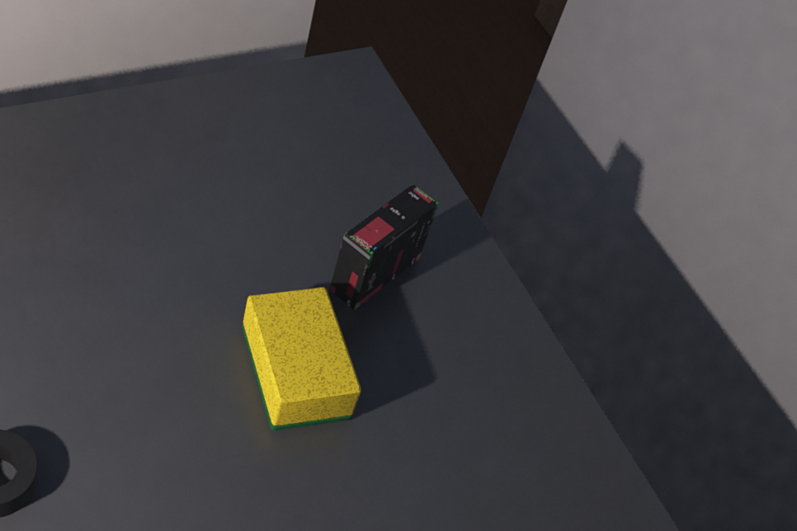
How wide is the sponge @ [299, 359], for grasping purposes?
69mm
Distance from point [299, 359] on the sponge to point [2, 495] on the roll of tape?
229mm
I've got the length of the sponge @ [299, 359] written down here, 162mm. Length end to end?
162mm
